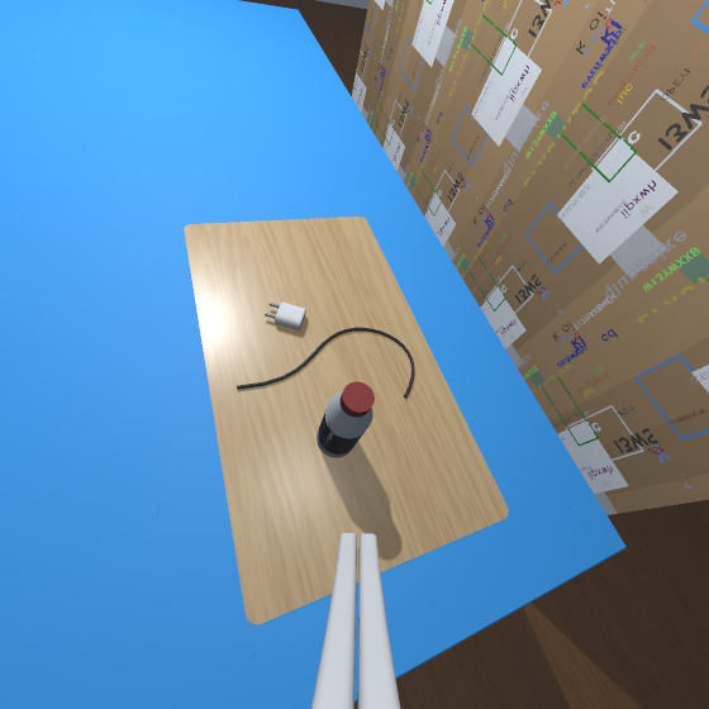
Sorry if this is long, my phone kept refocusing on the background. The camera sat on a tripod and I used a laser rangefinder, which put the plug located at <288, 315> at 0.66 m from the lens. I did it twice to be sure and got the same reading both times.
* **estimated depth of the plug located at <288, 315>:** 0.66 m
